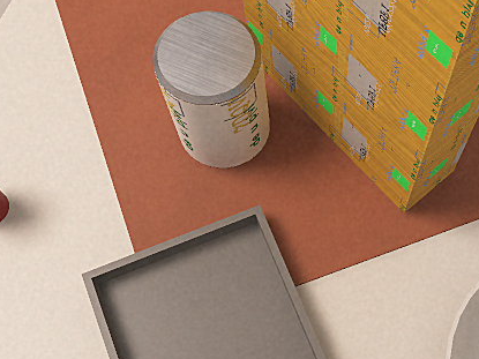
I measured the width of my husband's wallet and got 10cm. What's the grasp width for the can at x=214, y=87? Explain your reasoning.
Depth: about 48.7 cm
Edge pixels: (168, 105), (263, 73)
Span in the image = sqrt((263 - 168)^2 + (105 - 73)^2) = 100 px
Focal length: about 710 px
Real span = depth * span in the image / focal length = 48.7 * 100 / 710 = 6.9 cm
